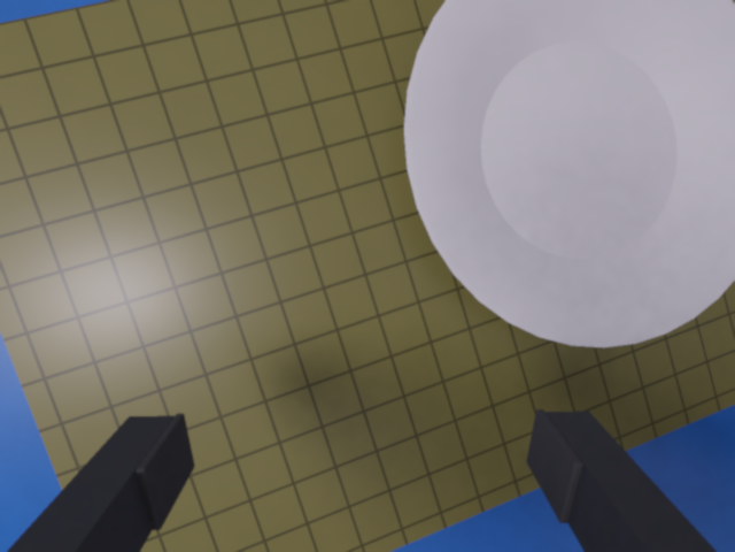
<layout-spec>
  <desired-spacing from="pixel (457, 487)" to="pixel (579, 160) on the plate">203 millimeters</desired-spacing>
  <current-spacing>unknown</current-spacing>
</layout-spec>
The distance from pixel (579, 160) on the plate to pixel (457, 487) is 164 millimeters.
